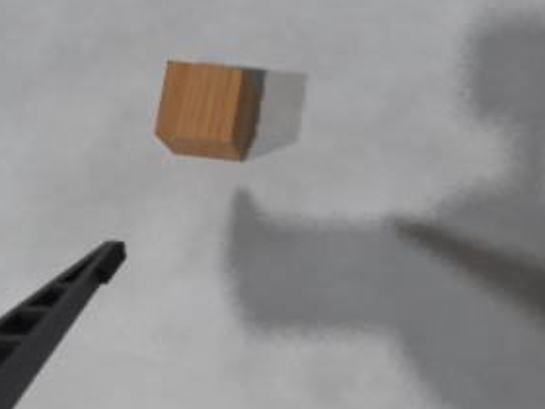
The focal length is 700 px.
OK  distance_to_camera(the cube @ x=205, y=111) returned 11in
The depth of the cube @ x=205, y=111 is 11in.
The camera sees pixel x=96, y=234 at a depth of 12in.
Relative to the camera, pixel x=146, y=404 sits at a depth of 11in.
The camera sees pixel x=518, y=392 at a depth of 11in.
